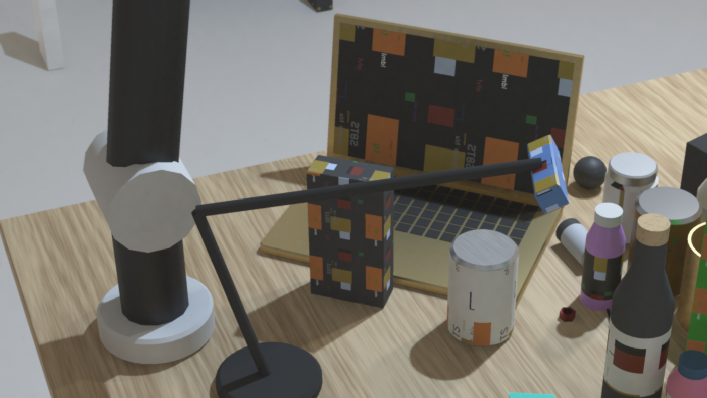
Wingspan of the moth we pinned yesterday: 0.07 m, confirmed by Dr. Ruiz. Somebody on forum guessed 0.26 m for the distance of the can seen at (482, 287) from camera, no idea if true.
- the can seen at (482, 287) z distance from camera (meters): 1.45
